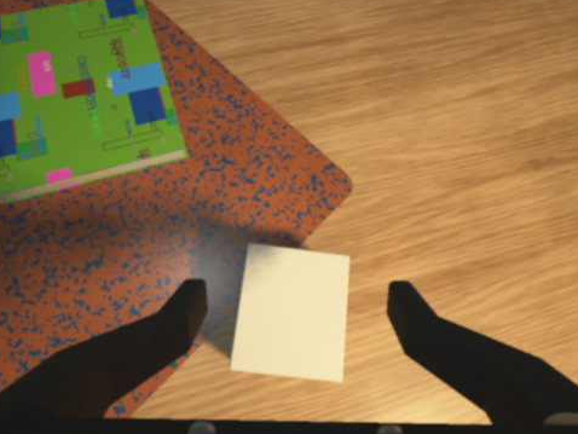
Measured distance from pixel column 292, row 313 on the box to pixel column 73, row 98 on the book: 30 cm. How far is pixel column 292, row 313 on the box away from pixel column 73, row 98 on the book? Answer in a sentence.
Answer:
The answer is 30 cm.
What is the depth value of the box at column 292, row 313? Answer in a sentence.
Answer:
The depth is 26.2 cm.
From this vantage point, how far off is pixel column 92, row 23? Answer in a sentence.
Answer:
The depth is 38.8 cm.
